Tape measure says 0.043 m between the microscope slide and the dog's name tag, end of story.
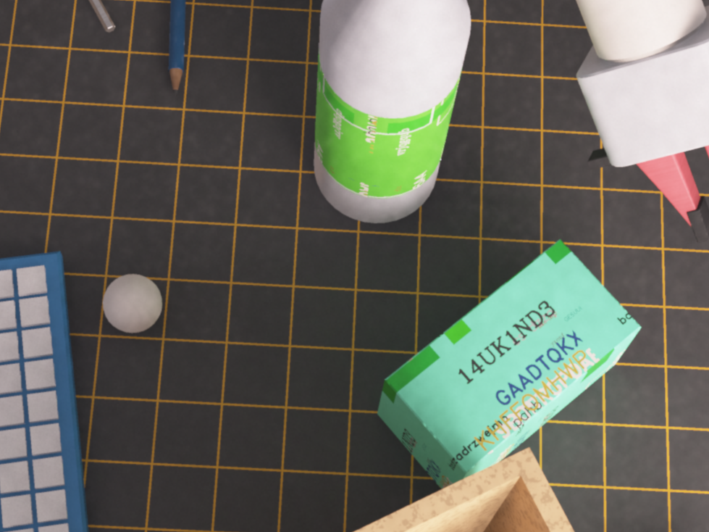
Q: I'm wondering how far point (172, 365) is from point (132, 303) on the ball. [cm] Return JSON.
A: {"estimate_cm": 4.8}
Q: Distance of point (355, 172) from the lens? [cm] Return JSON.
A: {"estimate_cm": 89}
